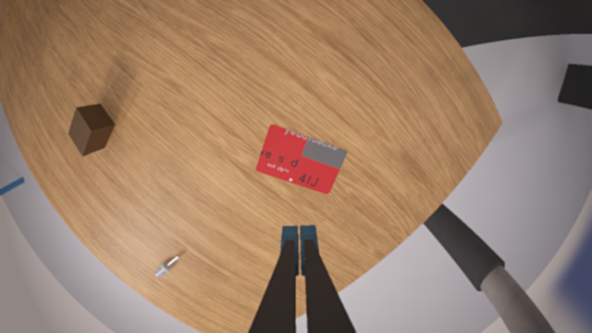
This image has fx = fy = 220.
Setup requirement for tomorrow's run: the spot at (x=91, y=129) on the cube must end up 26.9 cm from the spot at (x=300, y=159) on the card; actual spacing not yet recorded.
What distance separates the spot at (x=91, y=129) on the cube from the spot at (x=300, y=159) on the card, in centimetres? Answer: 25.6 cm
